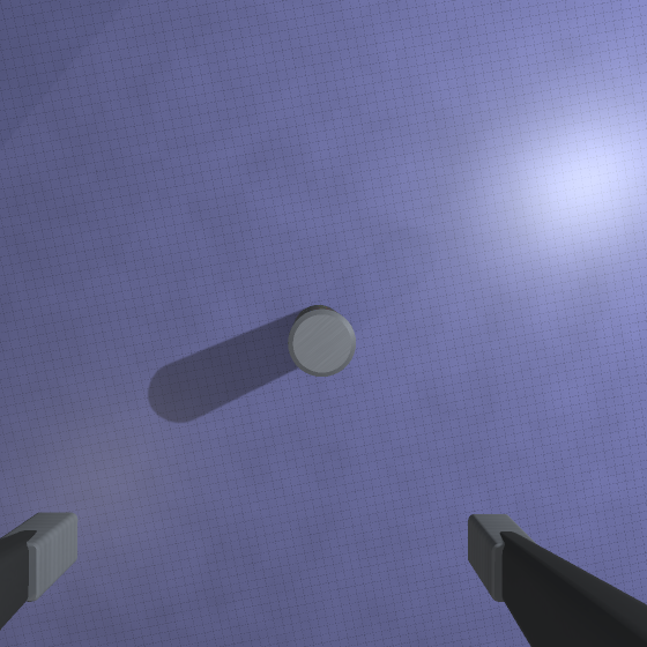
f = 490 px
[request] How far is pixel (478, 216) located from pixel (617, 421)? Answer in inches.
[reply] 11
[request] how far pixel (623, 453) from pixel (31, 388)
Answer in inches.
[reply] 25
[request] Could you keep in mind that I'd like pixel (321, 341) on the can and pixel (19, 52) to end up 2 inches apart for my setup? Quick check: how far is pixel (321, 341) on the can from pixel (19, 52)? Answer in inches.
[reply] 17
